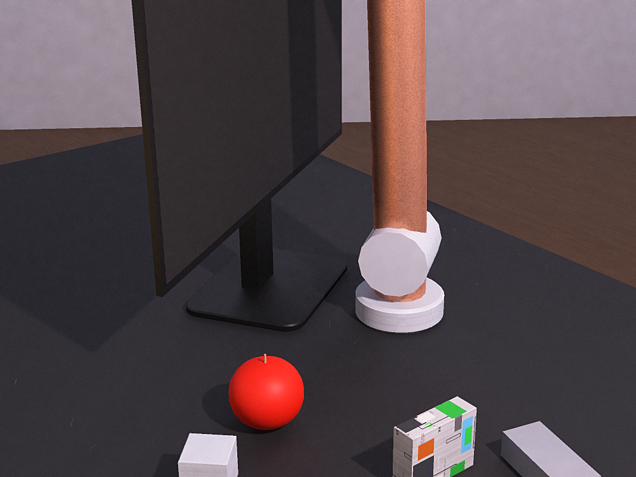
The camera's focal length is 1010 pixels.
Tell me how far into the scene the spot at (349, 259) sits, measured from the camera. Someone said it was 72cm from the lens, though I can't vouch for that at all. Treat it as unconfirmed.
150.1cm.
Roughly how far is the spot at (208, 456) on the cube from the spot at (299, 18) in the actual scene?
65.2cm.
